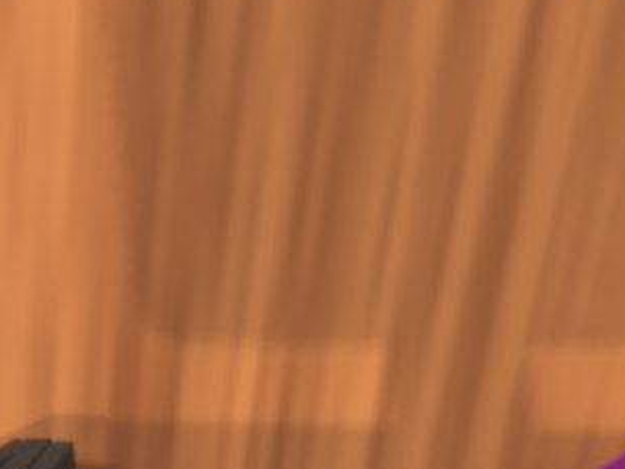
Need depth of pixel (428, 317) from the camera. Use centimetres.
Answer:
Approx. 9 cm.
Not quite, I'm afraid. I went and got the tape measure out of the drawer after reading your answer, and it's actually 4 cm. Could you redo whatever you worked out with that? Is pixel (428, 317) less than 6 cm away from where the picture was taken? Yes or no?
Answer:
Yes.
